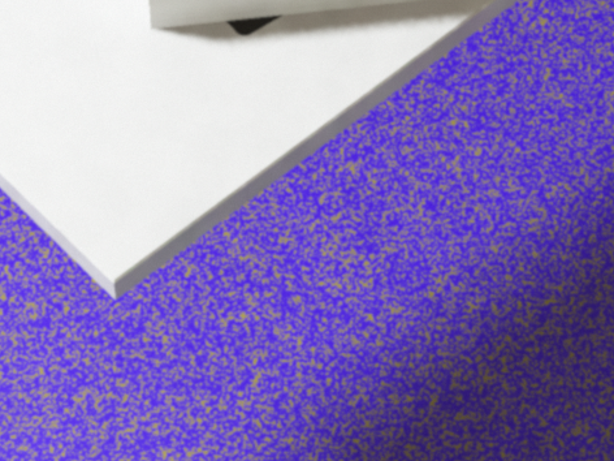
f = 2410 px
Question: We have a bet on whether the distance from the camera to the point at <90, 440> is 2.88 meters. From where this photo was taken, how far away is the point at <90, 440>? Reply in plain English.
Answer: 2.84 meters.

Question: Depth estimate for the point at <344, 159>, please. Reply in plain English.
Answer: Roughly 3.06 meters.

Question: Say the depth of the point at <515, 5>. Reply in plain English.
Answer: It's 3.2 meters away.

